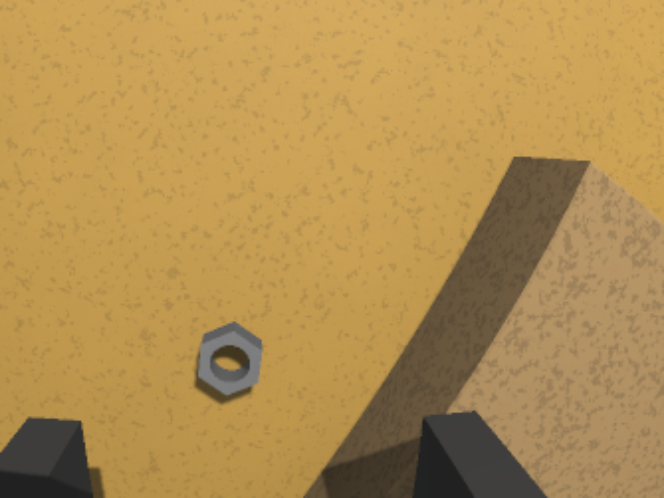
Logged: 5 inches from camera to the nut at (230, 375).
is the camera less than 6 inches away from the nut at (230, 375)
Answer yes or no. yes
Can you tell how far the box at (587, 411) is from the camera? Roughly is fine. 4 inches
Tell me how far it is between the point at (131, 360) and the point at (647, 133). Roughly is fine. 6 inches
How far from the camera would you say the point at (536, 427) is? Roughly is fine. 4 inches
